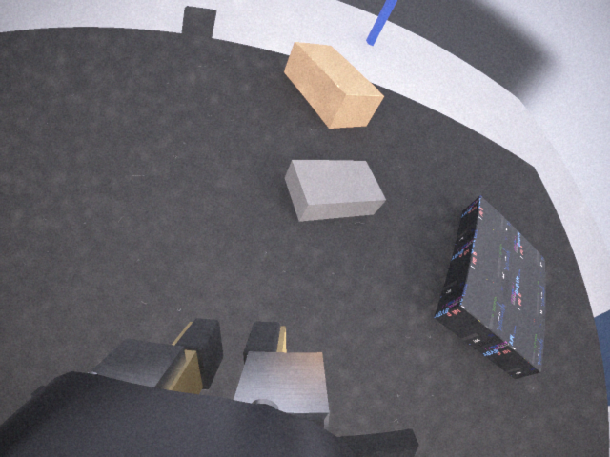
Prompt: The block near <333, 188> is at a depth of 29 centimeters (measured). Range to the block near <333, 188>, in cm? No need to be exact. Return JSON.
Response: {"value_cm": 29}

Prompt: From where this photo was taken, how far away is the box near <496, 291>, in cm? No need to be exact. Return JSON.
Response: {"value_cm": 27}

